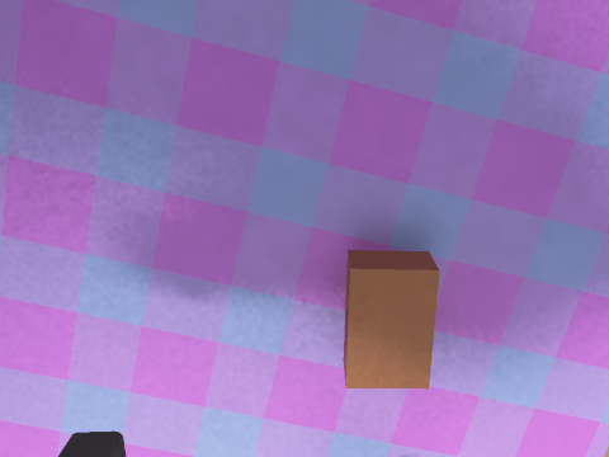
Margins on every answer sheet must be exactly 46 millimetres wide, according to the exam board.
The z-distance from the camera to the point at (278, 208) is 162 millimetres.
